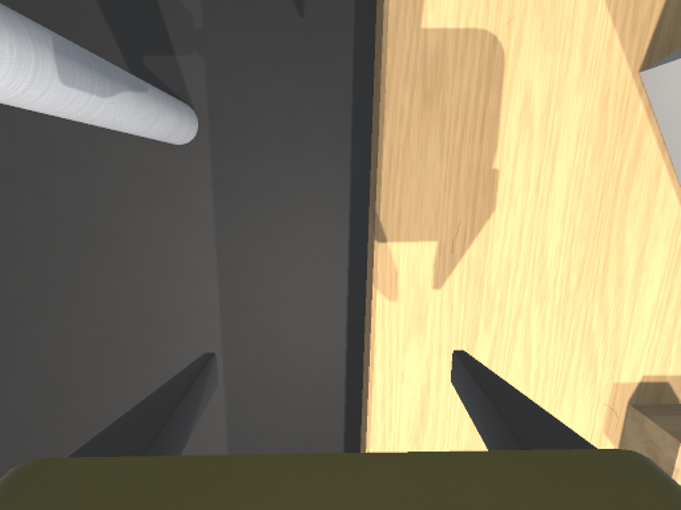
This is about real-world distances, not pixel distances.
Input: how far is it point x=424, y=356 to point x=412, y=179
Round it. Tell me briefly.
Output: The distance is about 9 centimeters.
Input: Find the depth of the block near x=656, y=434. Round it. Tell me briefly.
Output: Maybe 18 centimeters.
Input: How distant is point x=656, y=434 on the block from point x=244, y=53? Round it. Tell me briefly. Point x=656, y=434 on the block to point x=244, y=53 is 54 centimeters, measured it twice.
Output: 54 centimeters, as you mentioned.
